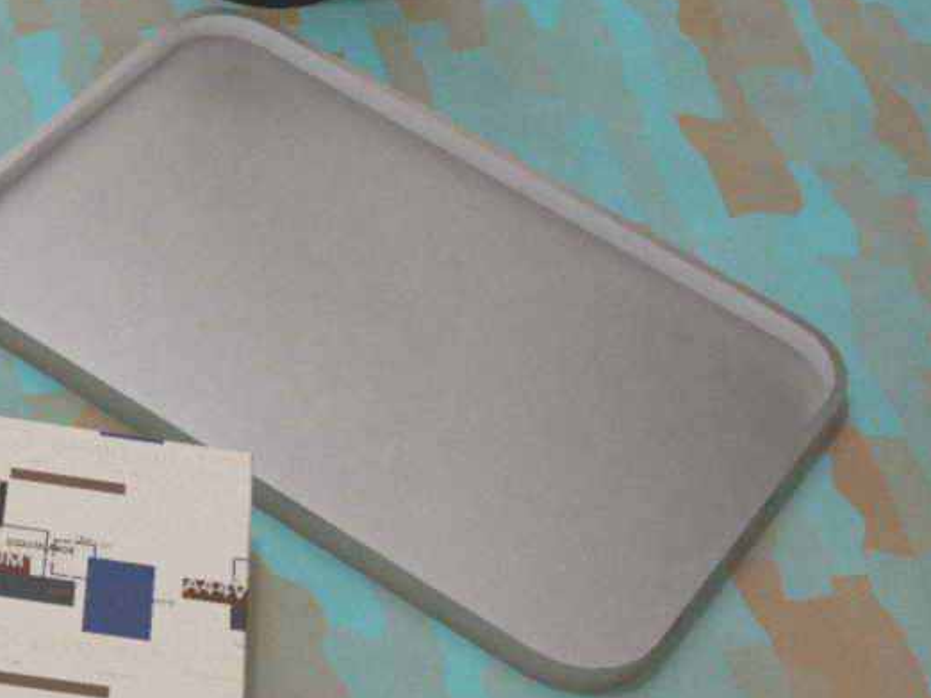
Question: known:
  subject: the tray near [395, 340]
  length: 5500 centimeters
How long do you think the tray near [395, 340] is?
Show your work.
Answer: 5500 centimeters can't be right, so I'll go by the picture.
Distance from the camera ≈ 102.2 cm
Endpoints: (54, 114), (738, 544)
Apparent span = √((738 - 54)² + (544 - 114)²) = 808 px
Focal length ≈ 2960 px
Real span = distance from the camera · apparent span / focal length = 102.2 · 808 / 2960 = 27.9 cm
